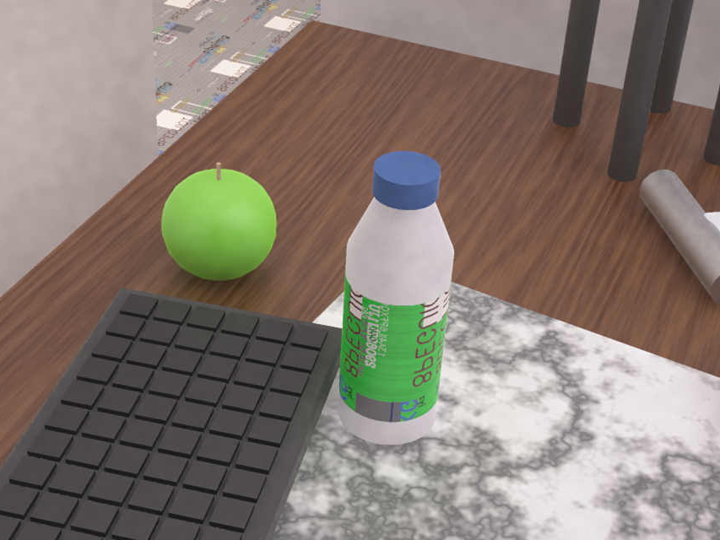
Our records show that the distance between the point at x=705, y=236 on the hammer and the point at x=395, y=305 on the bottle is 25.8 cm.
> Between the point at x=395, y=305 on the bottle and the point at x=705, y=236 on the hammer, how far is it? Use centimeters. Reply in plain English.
It's 25.8 centimeters.
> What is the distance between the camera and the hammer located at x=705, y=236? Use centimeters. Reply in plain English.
The camera is 77.1 centimeters from the hammer located at x=705, y=236.
